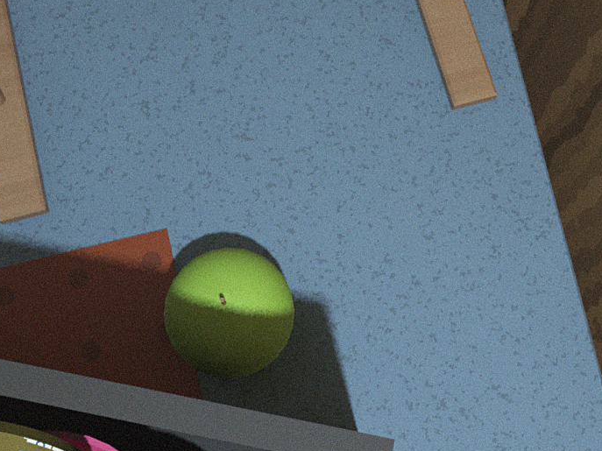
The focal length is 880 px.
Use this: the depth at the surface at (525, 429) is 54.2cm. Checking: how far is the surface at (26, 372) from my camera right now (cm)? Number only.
32.8

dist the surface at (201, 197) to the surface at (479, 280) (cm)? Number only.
19

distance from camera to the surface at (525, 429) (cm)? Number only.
54.2

